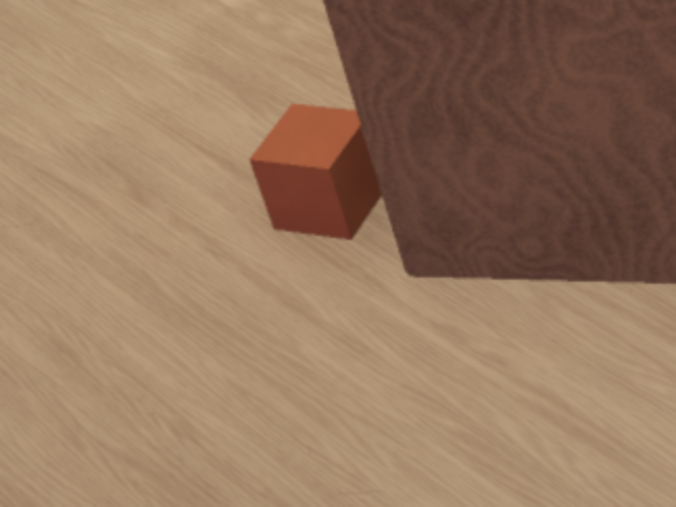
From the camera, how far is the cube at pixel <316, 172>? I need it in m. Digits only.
1.171
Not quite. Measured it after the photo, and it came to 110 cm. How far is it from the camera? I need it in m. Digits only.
1.1
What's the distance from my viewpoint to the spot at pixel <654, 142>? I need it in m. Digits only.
0.967
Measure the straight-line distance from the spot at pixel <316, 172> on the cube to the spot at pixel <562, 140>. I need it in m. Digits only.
0.172
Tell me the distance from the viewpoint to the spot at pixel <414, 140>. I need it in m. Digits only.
1.018
